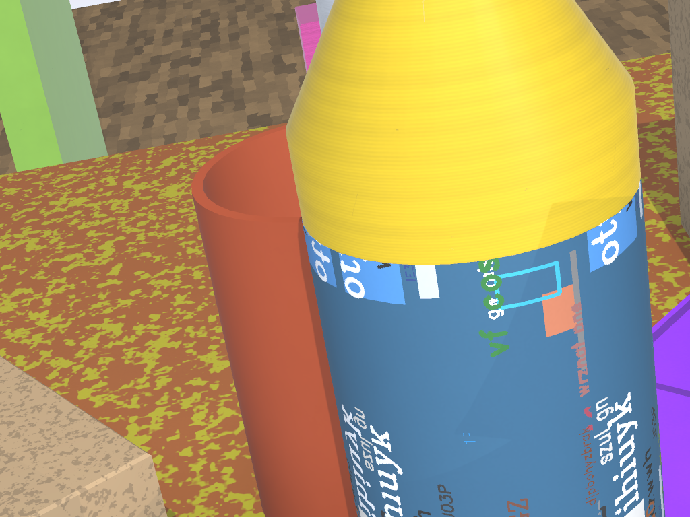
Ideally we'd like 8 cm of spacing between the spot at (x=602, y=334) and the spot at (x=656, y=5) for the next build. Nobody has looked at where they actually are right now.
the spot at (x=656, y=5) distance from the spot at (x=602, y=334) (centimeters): 343
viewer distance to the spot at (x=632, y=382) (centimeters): 27
